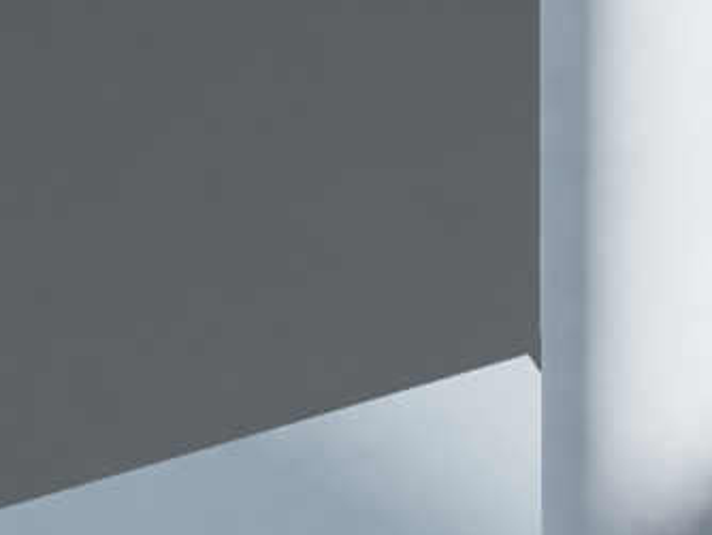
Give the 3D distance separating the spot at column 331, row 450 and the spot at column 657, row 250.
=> 25.3 inches
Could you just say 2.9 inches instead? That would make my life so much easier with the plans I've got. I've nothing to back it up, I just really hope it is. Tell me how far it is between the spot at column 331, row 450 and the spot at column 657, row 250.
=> 25.3 inches
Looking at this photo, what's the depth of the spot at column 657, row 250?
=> 38 inches
